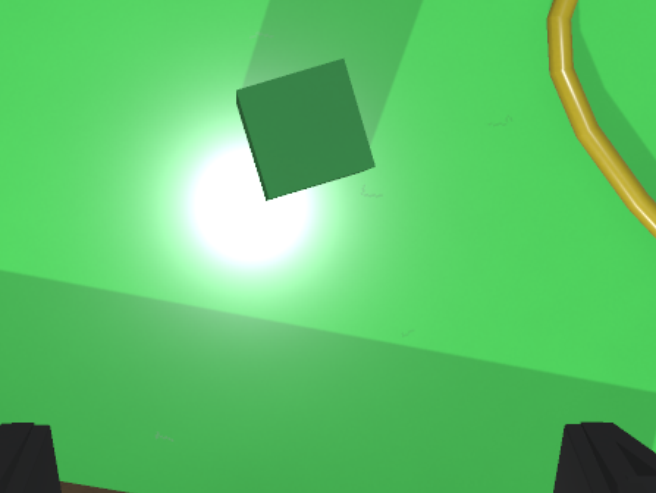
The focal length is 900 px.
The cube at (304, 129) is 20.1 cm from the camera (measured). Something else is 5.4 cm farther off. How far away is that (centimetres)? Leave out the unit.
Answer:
25.5
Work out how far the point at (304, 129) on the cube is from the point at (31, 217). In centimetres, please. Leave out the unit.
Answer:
7.3
